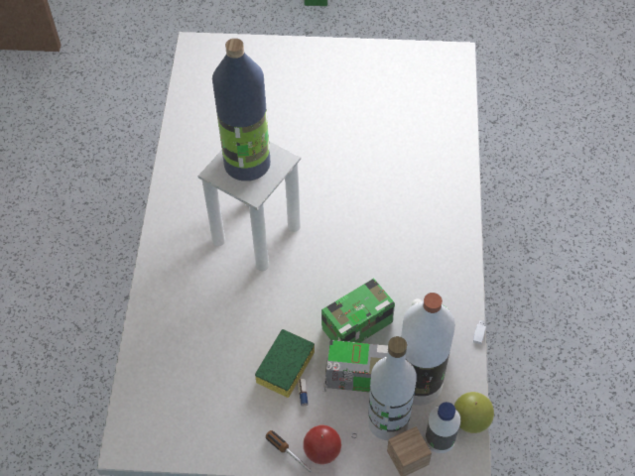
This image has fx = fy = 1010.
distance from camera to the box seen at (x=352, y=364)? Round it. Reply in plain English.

The camera sees the box seen at (x=352, y=364) at a depth of 1.8 m.

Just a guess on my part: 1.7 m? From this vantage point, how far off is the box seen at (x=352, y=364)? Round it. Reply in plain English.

The box seen at (x=352, y=364) has a depth from the camera of 1.8 m.

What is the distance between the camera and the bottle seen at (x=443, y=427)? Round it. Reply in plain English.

Relative to the camera, the bottle seen at (x=443, y=427) sits at a depth of 1.7 m.

